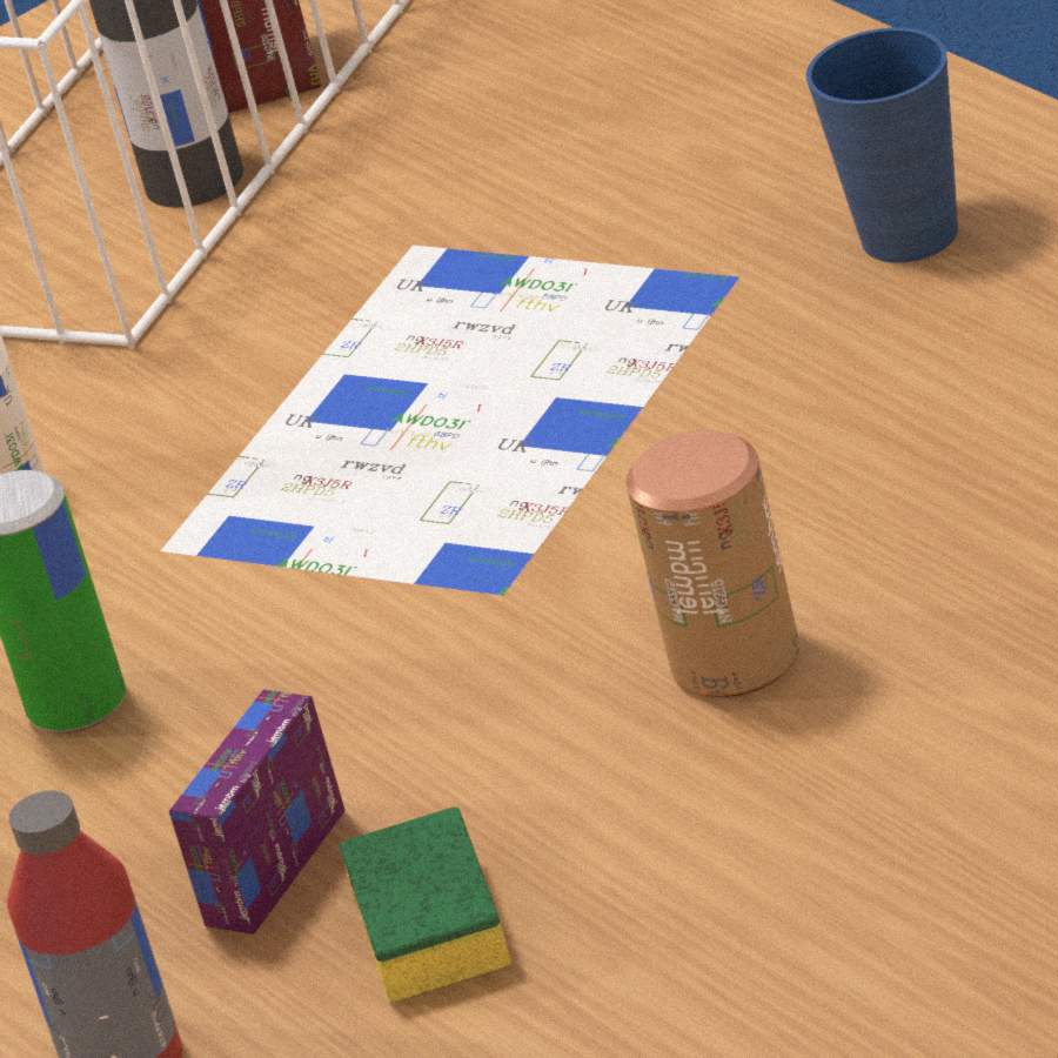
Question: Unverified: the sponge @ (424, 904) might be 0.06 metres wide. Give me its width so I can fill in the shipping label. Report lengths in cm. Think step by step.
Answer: Distance from the camera ~ 248.7 cm
Edge pixels: (363, 923), (485, 884)
Size in the image = sqrt((485 - 363)**2 + (923 - 884)**2) = 128 px
Focal length ~ 5290 px
True size = distance from the camera * size in the image / focal length = 248.7 * 128 / 5290 = 6.0 cm
